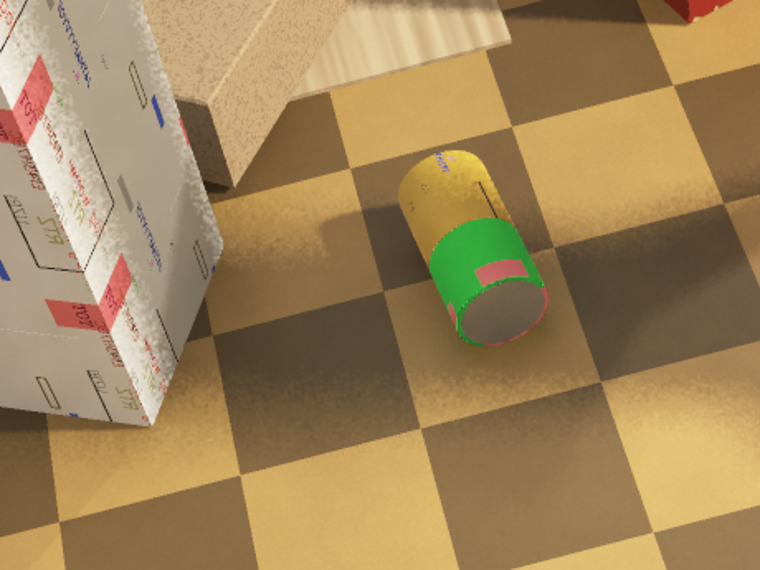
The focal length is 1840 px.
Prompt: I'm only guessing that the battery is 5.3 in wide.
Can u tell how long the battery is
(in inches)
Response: 2.2 in

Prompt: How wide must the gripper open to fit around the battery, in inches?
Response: 1 in

